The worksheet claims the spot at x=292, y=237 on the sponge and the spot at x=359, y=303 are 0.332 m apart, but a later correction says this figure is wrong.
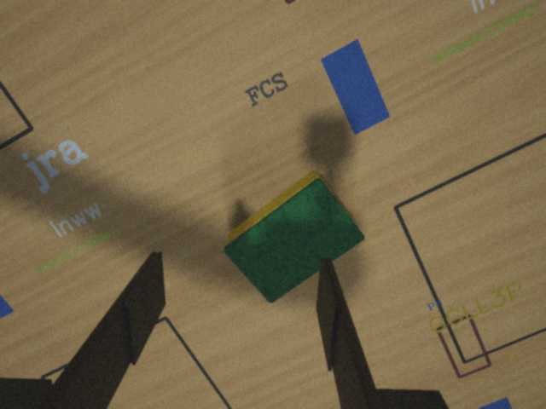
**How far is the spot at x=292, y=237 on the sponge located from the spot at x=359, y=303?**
0.108 m.

